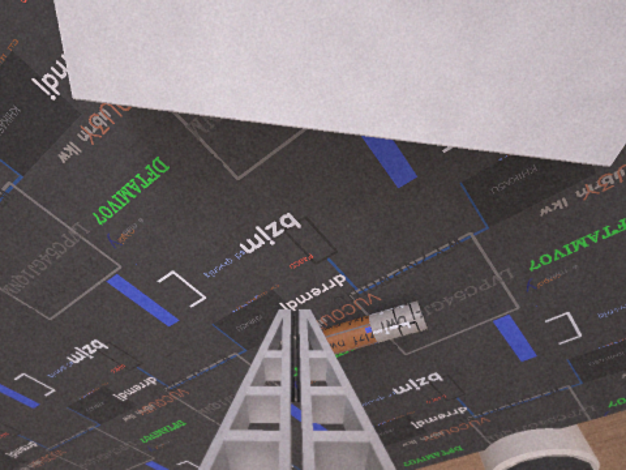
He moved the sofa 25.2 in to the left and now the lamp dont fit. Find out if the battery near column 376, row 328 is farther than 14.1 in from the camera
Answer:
no
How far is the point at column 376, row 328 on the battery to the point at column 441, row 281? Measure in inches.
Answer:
The Euclidean distance from the point at column 376, row 328 on the battery to the point at column 441, row 281 measures 2 in.
